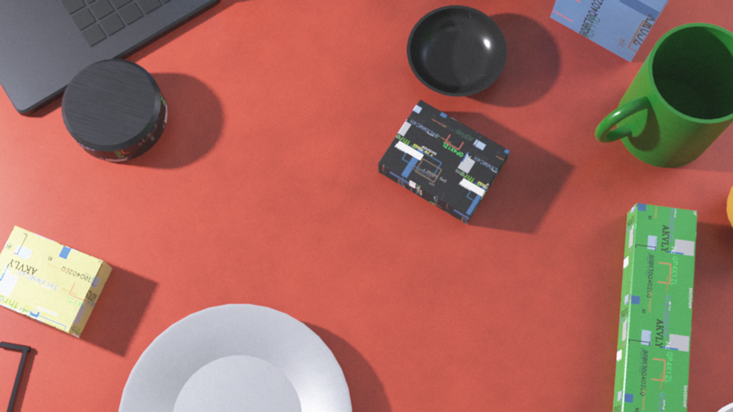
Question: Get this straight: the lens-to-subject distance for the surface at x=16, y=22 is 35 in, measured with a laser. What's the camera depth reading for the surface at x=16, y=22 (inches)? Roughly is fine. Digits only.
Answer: 35

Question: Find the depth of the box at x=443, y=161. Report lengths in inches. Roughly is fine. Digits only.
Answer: 33

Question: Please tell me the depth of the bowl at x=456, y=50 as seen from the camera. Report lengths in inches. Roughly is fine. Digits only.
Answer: 35

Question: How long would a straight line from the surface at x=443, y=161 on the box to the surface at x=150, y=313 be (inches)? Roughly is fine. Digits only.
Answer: 11

